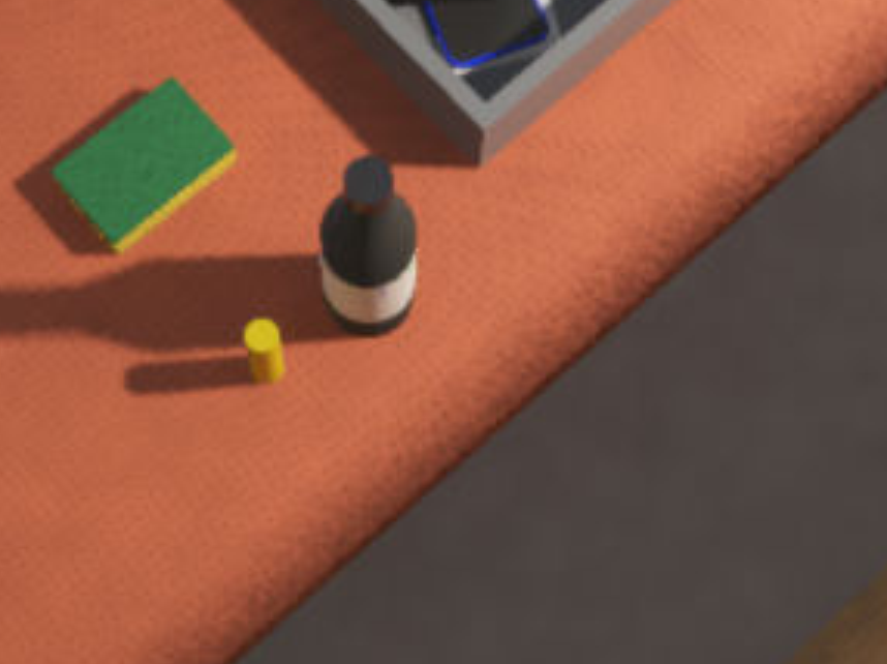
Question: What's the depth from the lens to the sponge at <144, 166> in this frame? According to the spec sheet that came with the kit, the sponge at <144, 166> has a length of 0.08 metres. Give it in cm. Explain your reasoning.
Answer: Physical span ≈ 8.0 cm (from the question)
Opposite edges: (80, 215), (206, 114)
Span in pixels = sqrt((206 - 80)^2 + (215 - 114)^2) = 161 px
Focal length ≈ 2200 px
Distance from the camera = focal length * physical span / span in pixels = 2200 * 8.0 / 161 = 109.3 cm
